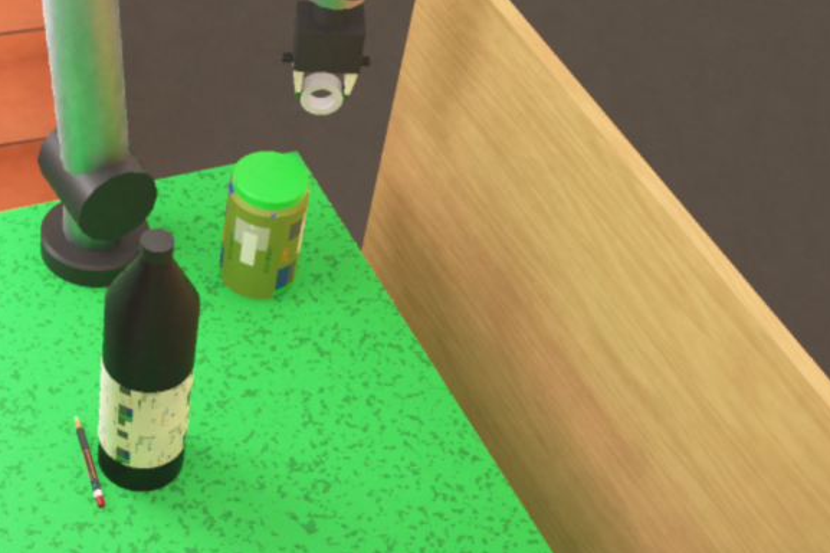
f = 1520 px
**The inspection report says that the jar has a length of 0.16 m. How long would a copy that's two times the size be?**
0.32 m

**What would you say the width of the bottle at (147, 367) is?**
0.08 m

